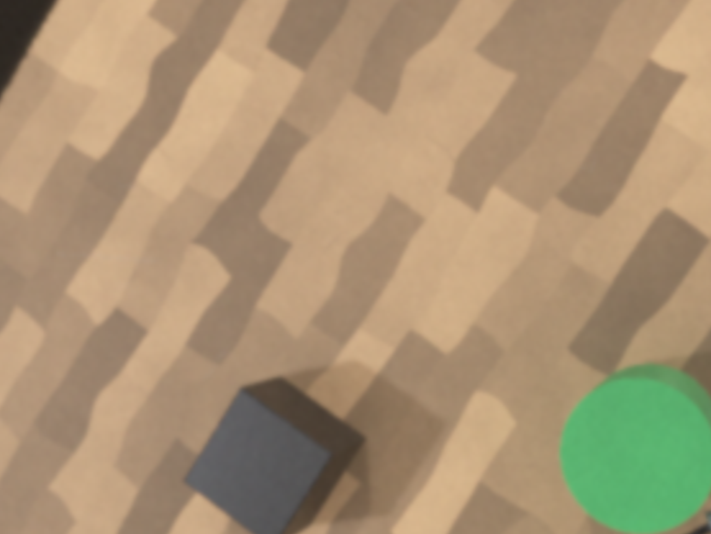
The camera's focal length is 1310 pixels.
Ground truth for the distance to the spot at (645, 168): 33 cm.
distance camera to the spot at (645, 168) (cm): 33
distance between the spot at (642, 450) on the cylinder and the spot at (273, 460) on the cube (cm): 9.2
